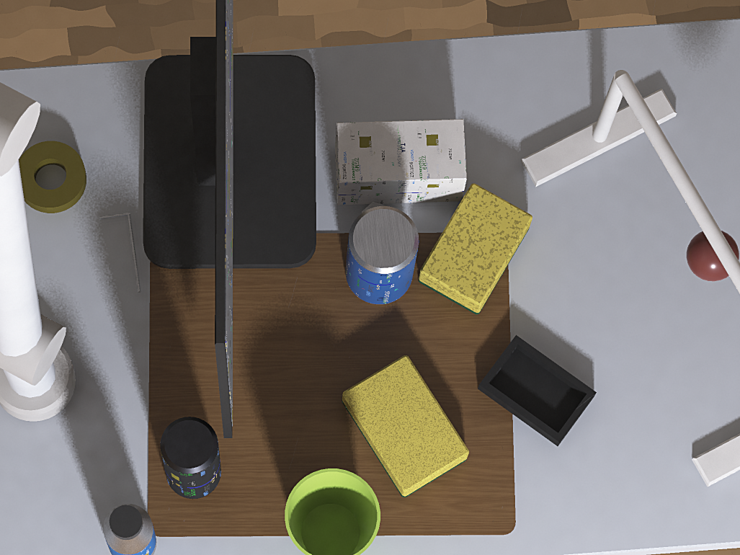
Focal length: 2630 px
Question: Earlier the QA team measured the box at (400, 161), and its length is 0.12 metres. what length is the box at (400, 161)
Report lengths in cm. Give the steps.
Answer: Physical span = 12.0 cm (given)
No estimate is needed, so the answer is 12.0 cm.
